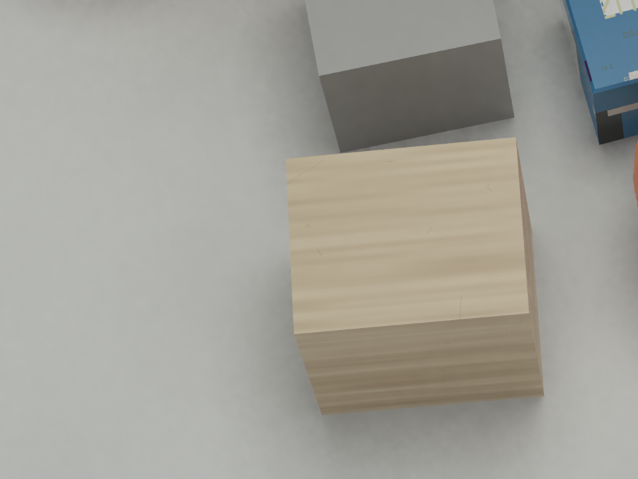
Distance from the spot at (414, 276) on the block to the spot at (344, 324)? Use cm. It comes to 2.1 centimetres.
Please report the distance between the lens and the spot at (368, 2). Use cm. I'd estimate 95.6 centimetres.
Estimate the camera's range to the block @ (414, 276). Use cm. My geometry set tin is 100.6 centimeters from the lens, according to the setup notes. Its depth is about 91.4 centimetres.
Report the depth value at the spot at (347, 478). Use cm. The spot at (347, 478) sits about 95.6 centimetres away.
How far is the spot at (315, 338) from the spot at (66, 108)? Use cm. I get 13.1 centimetres.
